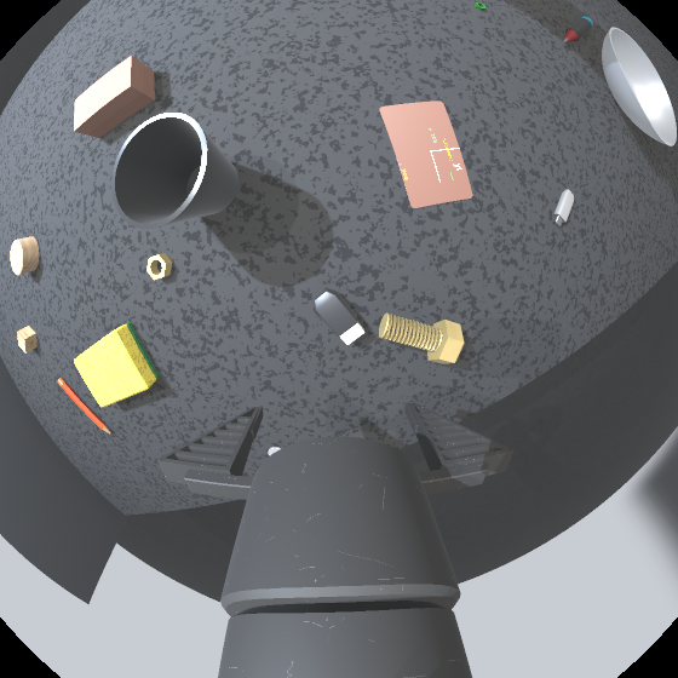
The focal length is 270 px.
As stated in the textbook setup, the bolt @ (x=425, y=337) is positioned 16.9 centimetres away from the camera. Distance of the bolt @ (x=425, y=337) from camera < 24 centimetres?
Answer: Yes.
